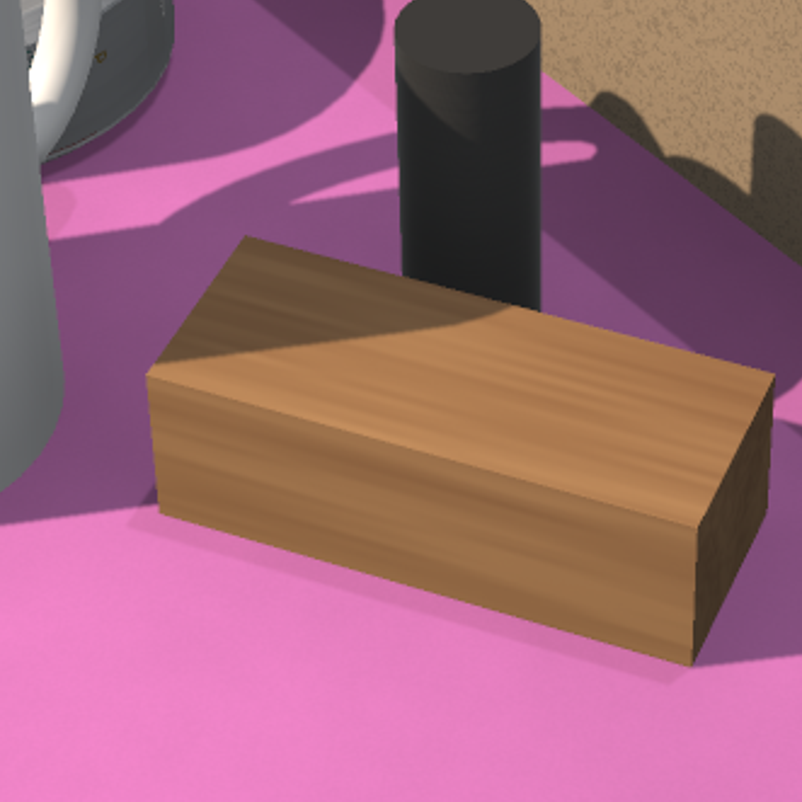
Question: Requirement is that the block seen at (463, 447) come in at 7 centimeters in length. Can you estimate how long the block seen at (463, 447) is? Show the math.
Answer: Distance ≈ 56.6 cm
Endpoints: (162, 355), (757, 528)
Size in the image = √((757 - 162)² + (528 - 355)²) = 620 px
Focal length ≈ 3510 px
True size = distance × size in the image / focal length = 56.6 × 620 / 3510 = 10.0 cm
